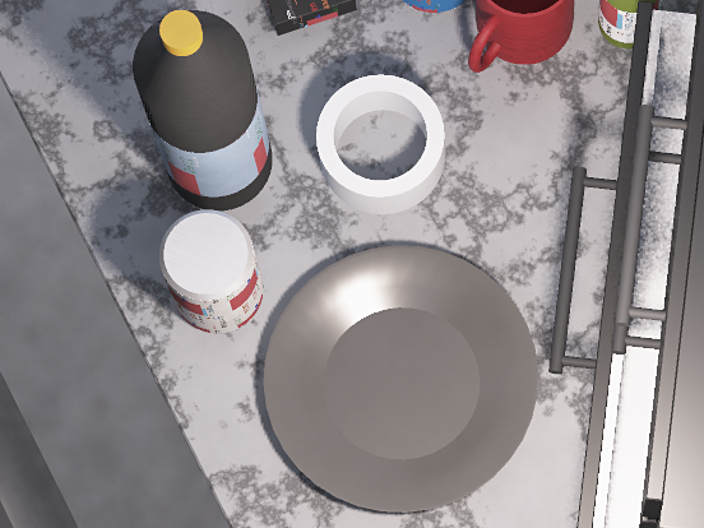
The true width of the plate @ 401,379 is 0.7 ft.
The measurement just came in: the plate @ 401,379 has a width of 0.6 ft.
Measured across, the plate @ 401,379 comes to 0.6 ft.
